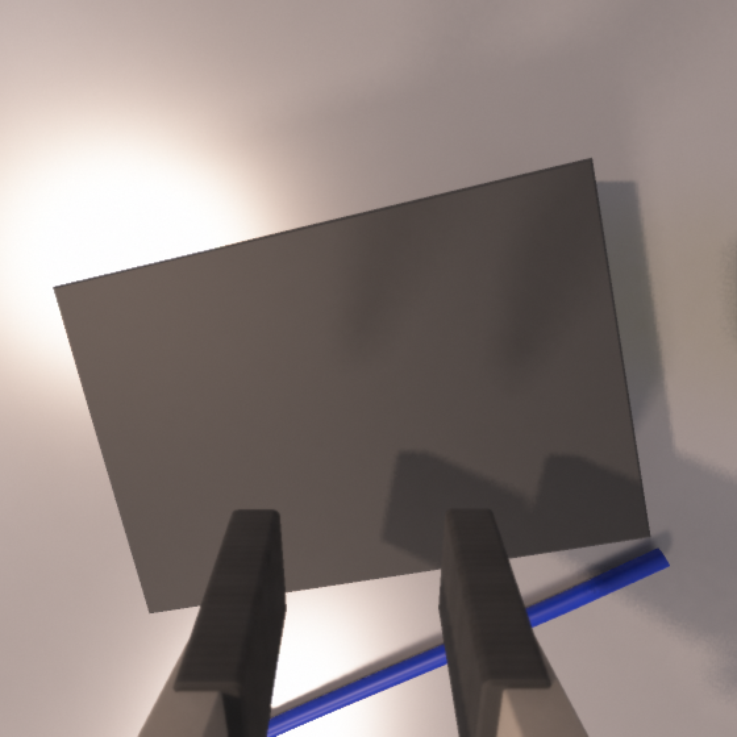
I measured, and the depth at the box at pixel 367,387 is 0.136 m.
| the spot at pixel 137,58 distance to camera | 0.161 m |
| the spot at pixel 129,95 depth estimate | 0.163 m |
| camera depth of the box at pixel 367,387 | 0.136 m |
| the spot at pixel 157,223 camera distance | 0.168 m |
